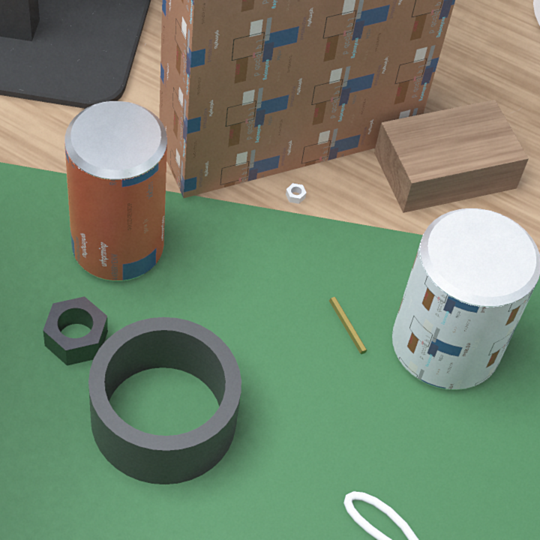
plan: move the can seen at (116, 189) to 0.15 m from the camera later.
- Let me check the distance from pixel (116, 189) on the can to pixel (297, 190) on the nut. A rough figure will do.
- 0.19 m
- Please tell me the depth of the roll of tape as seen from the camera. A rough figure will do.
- 0.83 m
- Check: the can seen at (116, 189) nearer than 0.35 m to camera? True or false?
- false
